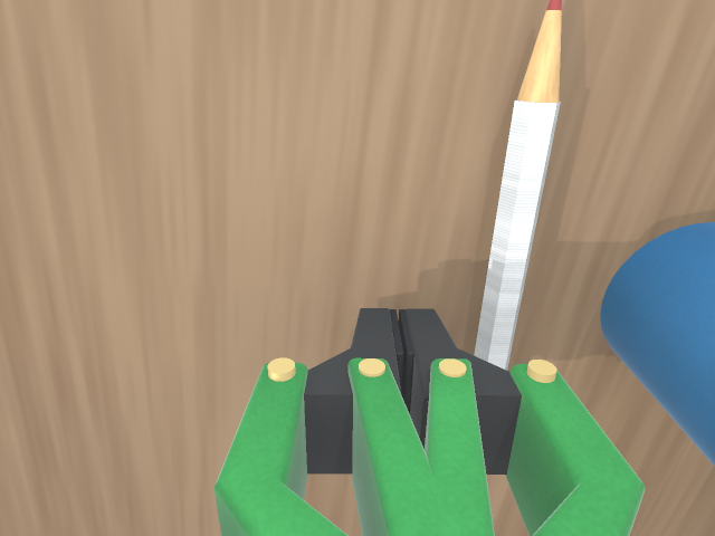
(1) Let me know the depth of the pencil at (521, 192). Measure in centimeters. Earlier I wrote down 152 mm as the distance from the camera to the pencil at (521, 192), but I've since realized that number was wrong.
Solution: 8.7
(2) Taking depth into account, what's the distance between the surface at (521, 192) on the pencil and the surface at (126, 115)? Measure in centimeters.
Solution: 7.7
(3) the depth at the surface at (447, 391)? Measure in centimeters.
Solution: 7.1
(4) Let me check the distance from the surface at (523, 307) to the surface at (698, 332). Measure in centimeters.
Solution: 3.4
